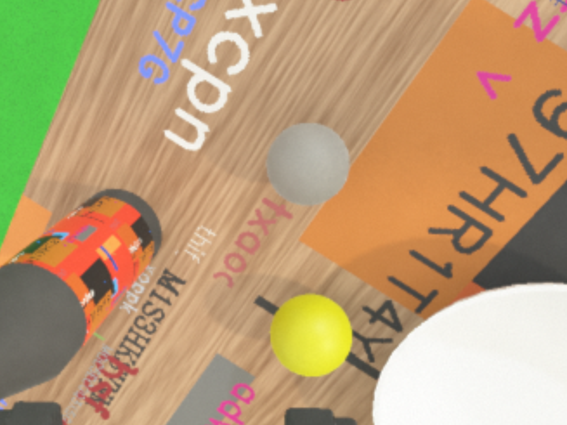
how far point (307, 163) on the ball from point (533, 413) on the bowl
Around 8.1 inches.
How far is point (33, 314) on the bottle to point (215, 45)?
Roughly 6.4 inches in a straight line.
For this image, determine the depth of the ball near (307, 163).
Roughly 10.9 inches from the viewpoint.
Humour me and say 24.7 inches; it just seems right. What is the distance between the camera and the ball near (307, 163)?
Maybe 10.9 inches.
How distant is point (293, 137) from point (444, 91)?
About 3.1 inches apart.
